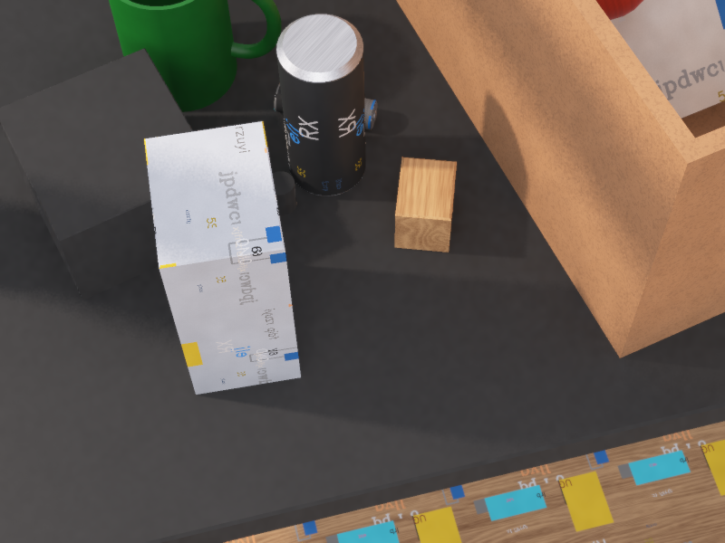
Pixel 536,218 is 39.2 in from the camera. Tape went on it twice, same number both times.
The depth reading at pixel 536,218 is 39.2 in.
